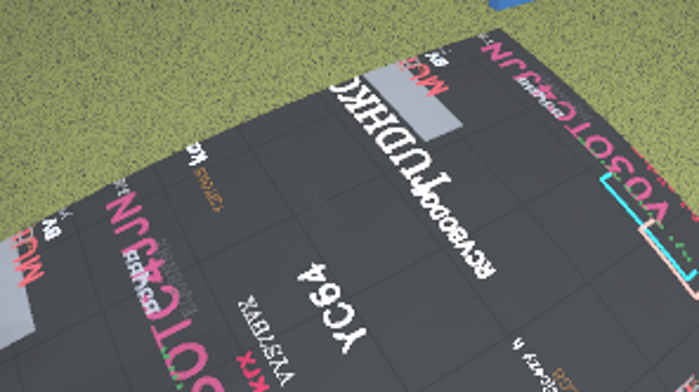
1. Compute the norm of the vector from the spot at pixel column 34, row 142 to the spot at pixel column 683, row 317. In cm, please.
about 140 cm
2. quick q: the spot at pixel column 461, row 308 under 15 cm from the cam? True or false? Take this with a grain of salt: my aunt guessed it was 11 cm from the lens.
false
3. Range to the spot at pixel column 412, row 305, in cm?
about 20 cm
